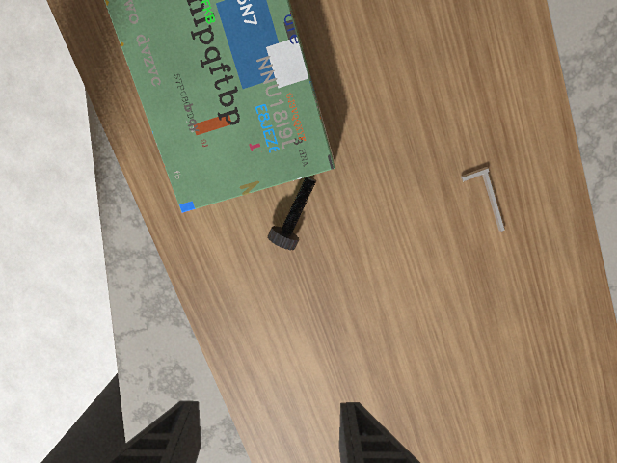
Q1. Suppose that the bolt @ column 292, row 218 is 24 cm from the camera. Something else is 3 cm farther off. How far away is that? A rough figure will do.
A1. 27 cm

